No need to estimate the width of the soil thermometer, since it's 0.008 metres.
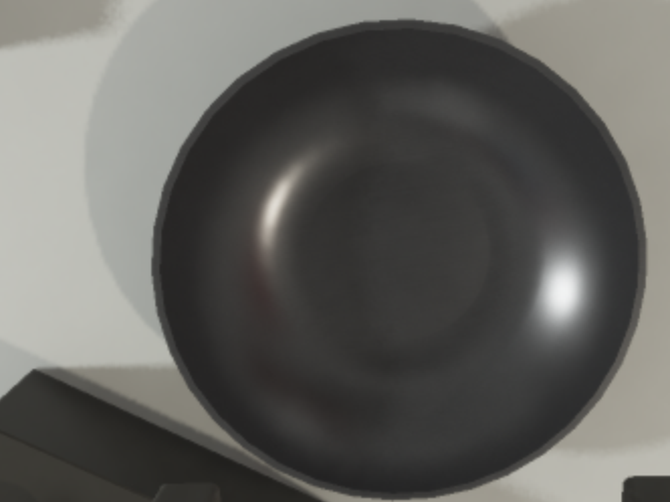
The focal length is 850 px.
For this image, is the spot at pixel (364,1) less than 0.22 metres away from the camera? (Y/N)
N.
